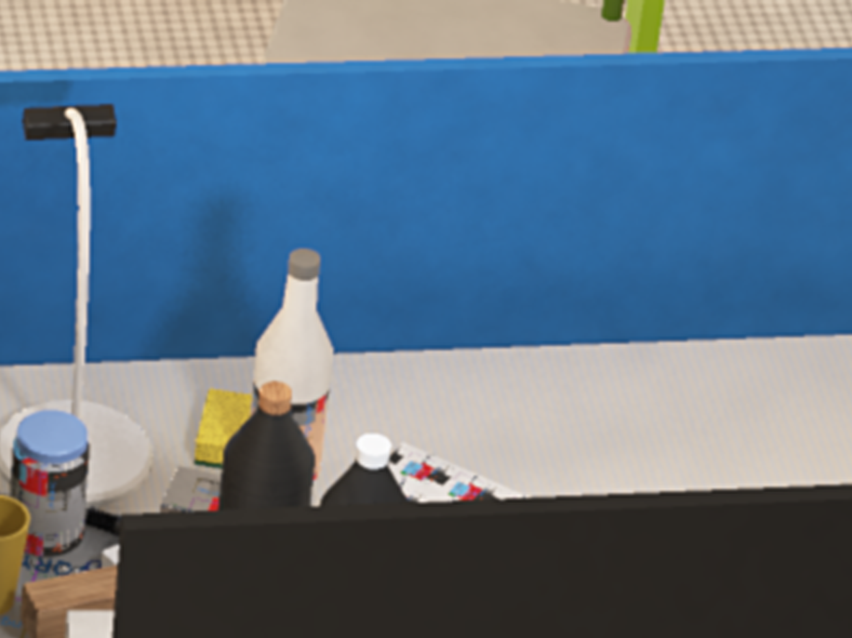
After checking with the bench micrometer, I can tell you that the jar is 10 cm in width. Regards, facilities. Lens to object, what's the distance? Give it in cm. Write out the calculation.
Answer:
Physical size ≈ 10.0 cm (your figure)
Opposite edges: (12, 480), (85, 486)
Size in the image = √((85 - 12)² + (486 - 480)²) = 73 px
Focal length ≈ 5000 px
Distance = focal length × physical size / size in the image = 5000 × 10.0 / 73 = 684.9 cm
